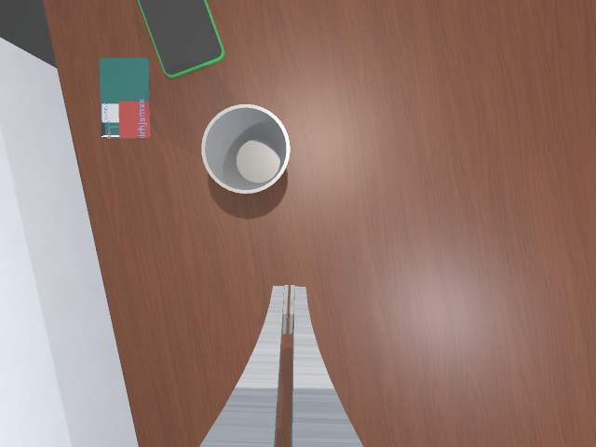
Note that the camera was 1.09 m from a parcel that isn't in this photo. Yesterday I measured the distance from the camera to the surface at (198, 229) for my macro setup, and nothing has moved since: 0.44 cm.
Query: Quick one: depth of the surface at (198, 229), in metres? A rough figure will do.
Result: Roughly 0.44 m. The 0.44 cm figure must have the wrong number or unit.
